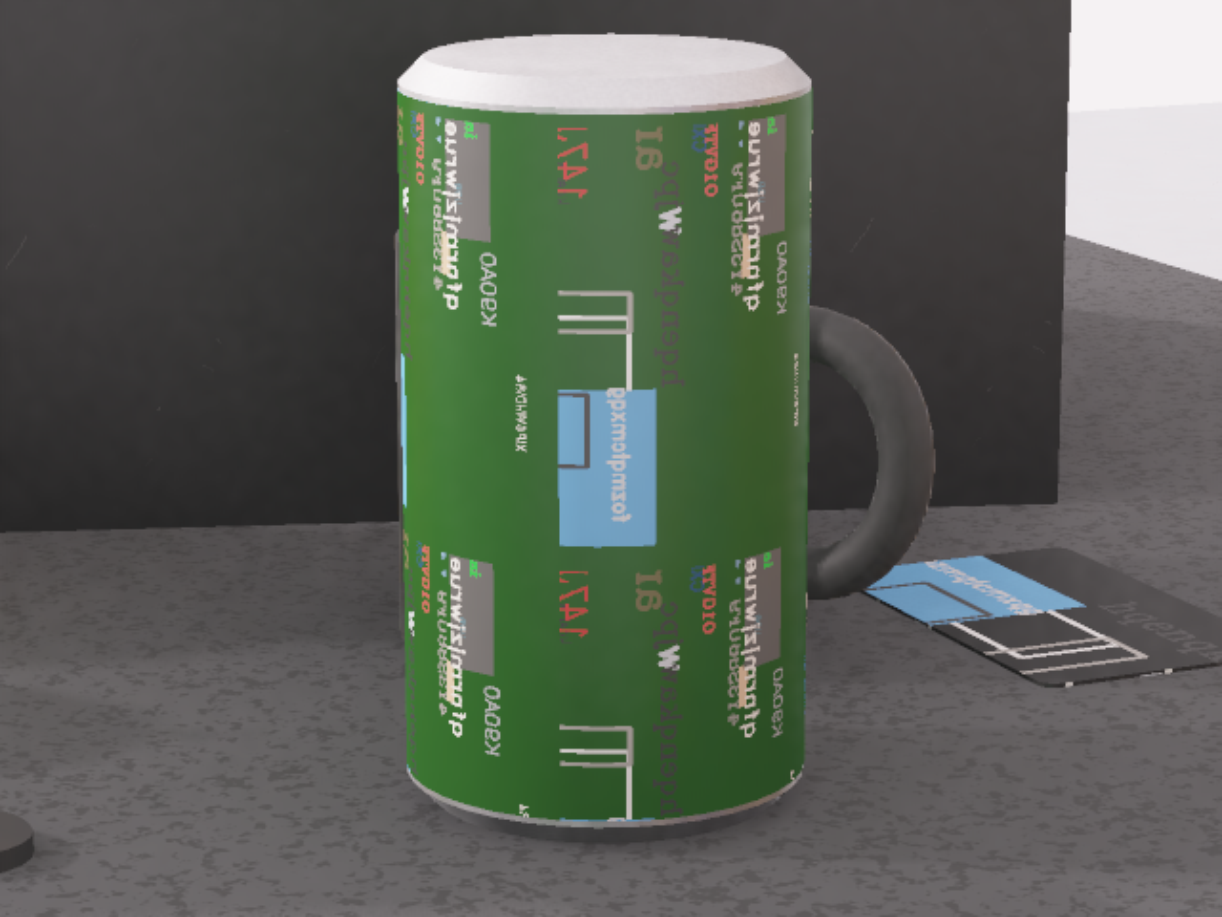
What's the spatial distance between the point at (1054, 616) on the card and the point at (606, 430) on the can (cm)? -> about 17.4 cm
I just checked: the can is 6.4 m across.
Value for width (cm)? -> It looks closer to 6.4 cm, so I'd double-check that 6.4 m.
